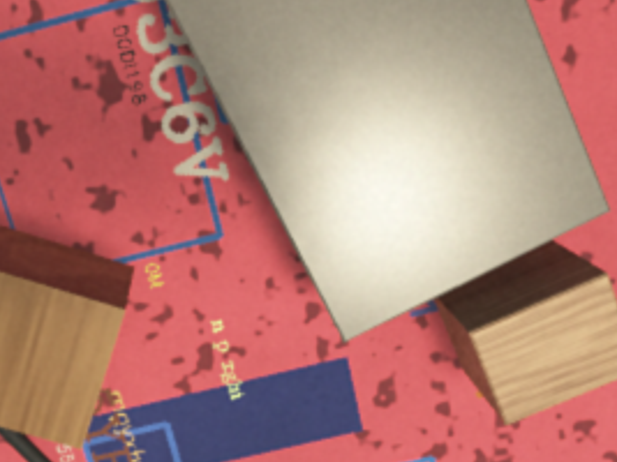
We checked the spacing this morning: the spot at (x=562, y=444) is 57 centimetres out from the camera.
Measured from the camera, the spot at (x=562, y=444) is 57 centimetres away.
